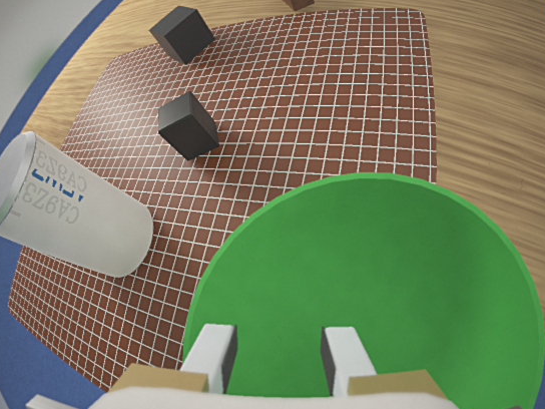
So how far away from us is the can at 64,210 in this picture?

The depth is 15.5 centimetres.

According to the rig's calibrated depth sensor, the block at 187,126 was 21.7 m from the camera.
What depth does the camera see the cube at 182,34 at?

The depth is 29 centimetres.

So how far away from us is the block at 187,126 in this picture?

It looks closer to 21.7 centimetres, so I'd double-check that 21.7 m.

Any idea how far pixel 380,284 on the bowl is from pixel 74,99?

~48.7 centimetres

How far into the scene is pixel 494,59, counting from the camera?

The camera is 19.5 centimetres from pixel 494,59.

